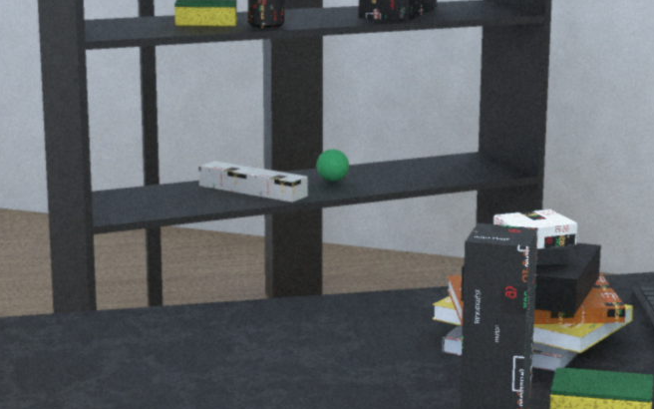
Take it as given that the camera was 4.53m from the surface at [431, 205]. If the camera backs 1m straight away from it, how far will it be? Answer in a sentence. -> That comes to 5.53m.
